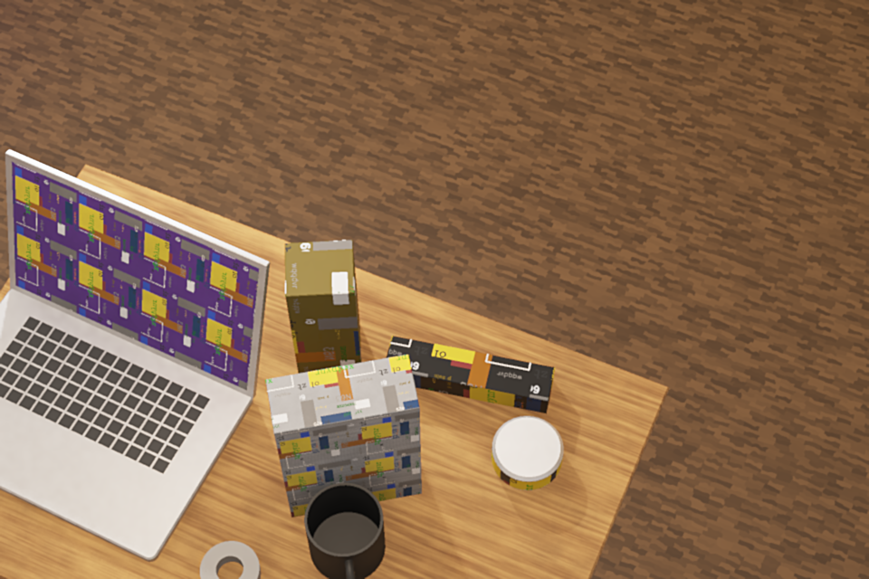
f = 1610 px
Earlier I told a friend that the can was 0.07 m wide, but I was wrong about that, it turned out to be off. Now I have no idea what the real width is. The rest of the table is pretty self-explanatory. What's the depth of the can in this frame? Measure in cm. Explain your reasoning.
True size ≈ 8.5 cm
Edge pixels: (491, 453), (563, 453)
Size in pixels = 563 - 491 = 72 px
Depth = focal length × true size / size in pixels = 1610 × 8.5 / 72 = 190.1 cm
